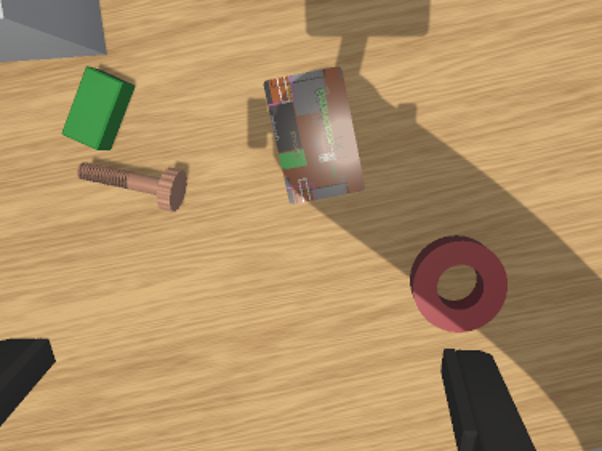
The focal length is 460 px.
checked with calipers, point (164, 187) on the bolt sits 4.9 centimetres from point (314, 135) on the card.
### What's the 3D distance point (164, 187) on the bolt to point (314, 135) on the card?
4.9 centimetres.

